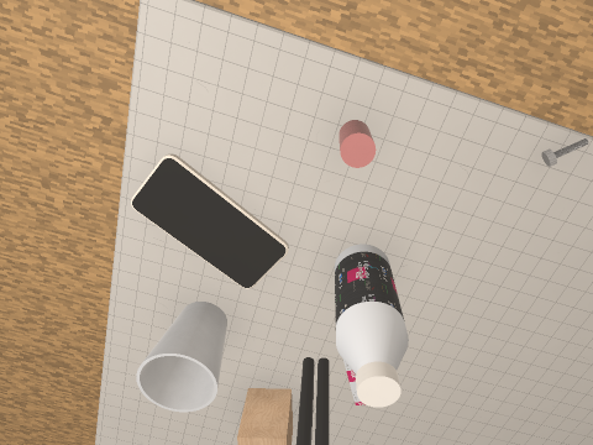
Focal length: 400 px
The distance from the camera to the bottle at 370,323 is 30 cm.
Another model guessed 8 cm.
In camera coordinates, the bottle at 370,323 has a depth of 30 cm.
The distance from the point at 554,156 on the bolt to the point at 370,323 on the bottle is 22 cm.
